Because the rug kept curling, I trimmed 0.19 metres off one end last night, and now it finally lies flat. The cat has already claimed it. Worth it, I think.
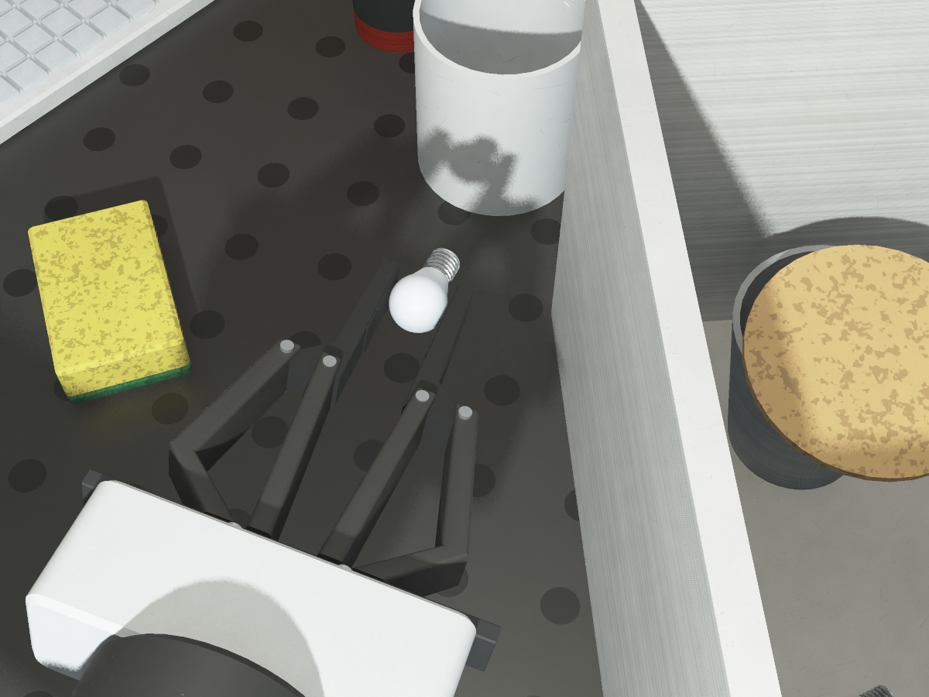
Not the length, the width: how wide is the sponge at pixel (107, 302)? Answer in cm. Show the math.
Distance ≈ 61.6 cm
Endpoints: (45, 317), (170, 284)
Size in pixels = √((170 - 45)² + (317 - 284)²) = 129 px
Focal length ≈ 1310 px
Real size = distance × size in pixels / focal length = 61.6 × 129 / 1310 = 6.1 cm
